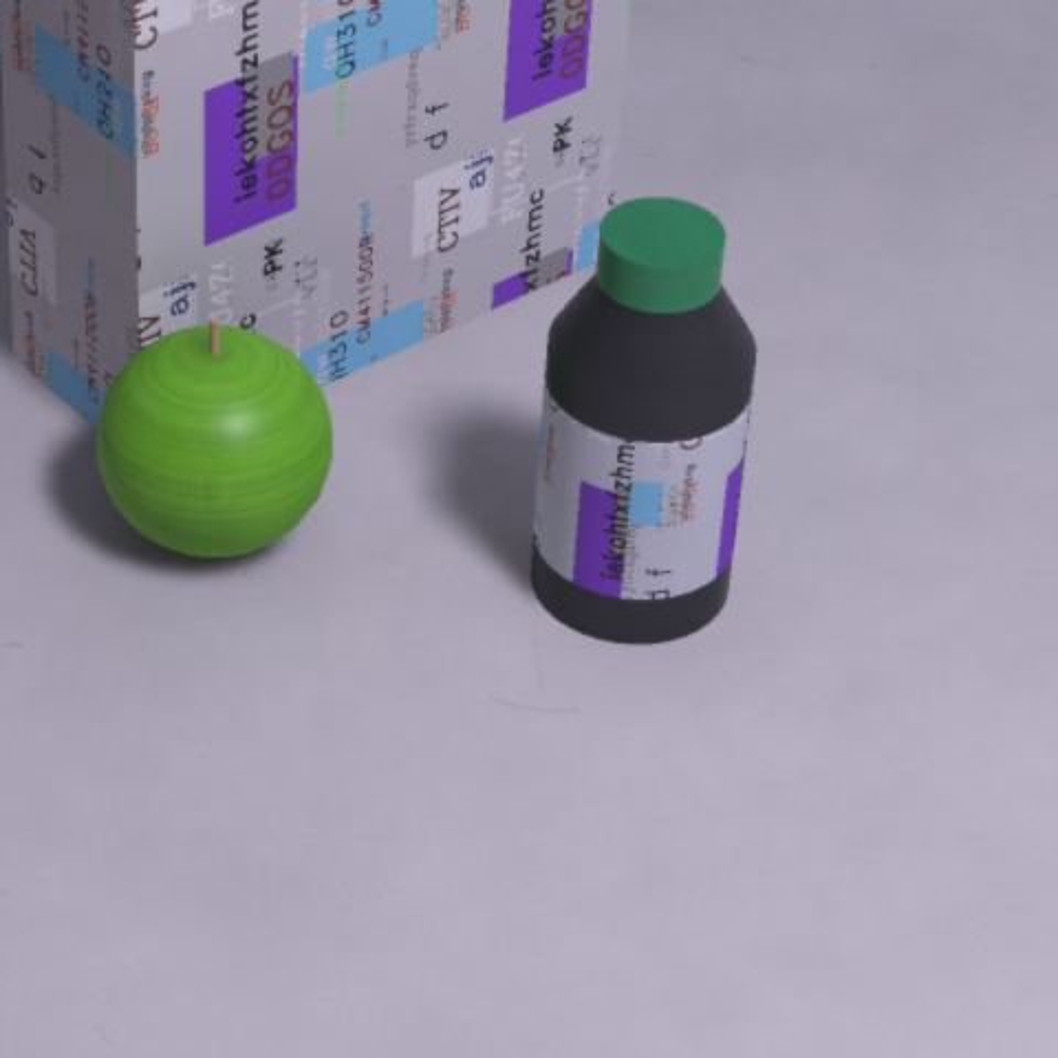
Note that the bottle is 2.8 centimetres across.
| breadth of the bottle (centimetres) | 2.8 |
